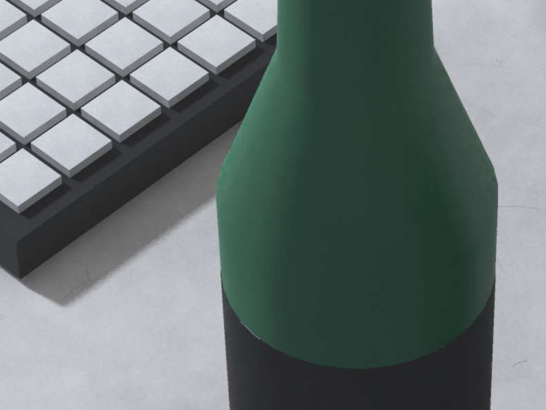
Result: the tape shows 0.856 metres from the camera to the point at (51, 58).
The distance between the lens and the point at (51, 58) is 0.856 metres.
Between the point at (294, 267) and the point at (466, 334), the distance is 0.05 metres.
